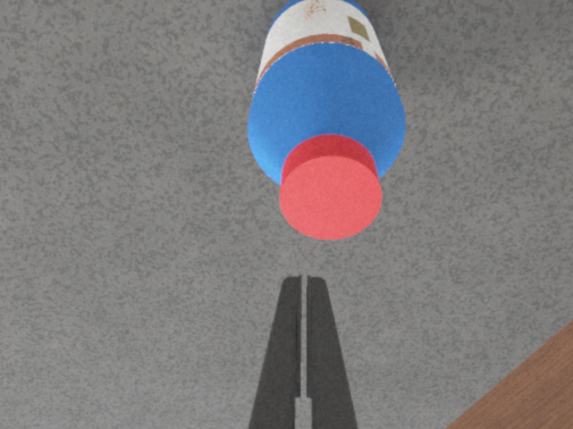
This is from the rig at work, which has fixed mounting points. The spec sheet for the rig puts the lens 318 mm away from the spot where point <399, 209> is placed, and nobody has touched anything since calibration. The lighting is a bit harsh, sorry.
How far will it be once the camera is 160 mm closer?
158 mm
